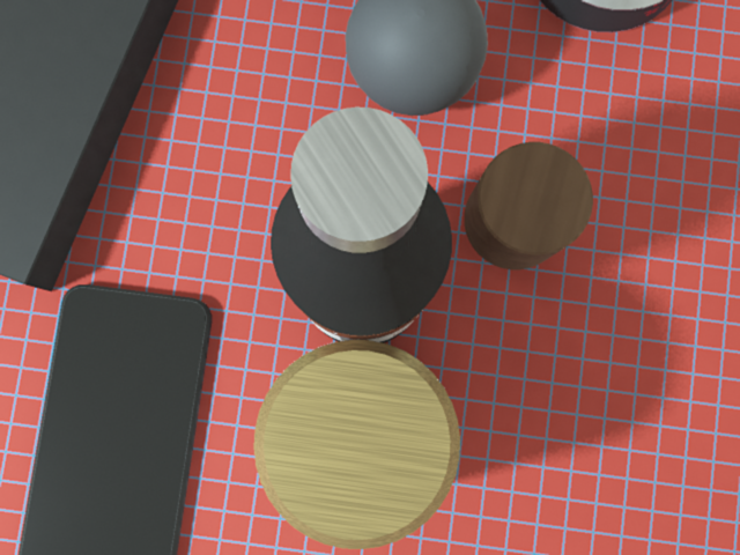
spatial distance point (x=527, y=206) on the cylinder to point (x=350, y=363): 117 mm
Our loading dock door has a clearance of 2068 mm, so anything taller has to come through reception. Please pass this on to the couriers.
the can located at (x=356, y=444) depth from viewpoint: 294 mm
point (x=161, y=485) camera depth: 391 mm
